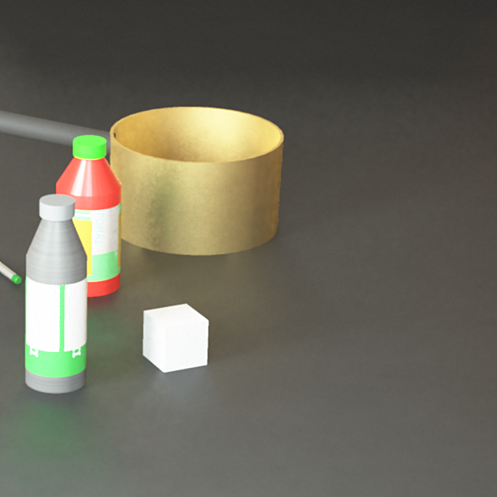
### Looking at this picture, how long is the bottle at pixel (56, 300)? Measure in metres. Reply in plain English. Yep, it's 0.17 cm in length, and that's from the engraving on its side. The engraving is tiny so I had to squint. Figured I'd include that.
Roughly 0.17 m. The 0.17 cm figure must have the wrong number or unit.

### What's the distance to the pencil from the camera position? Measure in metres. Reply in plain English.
Roughly 2.71 m from the viewpoint.

